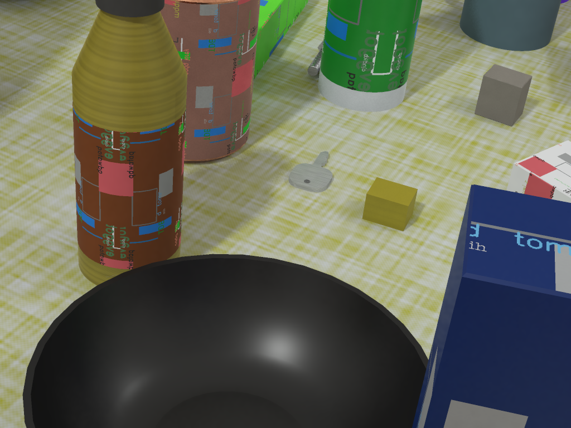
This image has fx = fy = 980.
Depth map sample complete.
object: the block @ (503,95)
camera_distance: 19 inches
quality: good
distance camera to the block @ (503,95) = 19 inches
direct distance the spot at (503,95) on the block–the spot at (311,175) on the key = 5 inches
